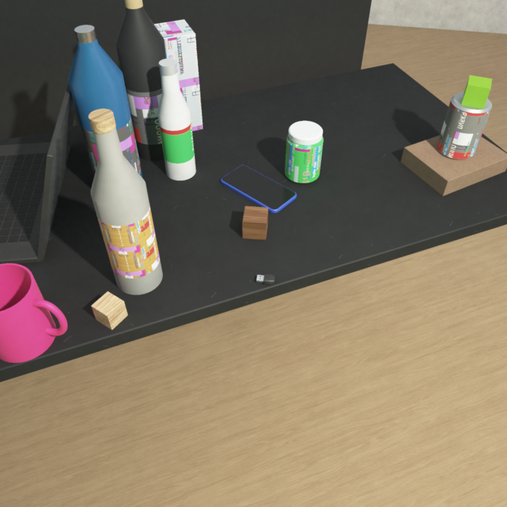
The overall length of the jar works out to 11.8 cm.
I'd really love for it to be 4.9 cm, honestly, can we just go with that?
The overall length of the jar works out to 11.8 cm.
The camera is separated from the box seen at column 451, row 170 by 99.4 cm.
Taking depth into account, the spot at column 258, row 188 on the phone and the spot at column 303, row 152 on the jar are 11.1 cm apart.
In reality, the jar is 6.8 cm wide.
